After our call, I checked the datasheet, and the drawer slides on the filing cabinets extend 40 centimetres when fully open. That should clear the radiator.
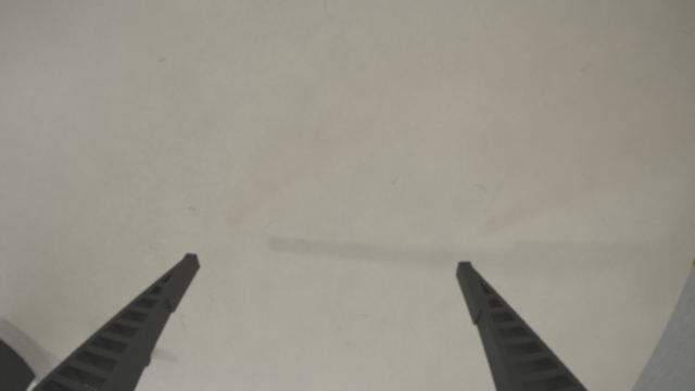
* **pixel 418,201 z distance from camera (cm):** 13.8
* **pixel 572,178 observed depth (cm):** 13
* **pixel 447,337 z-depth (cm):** 17.3
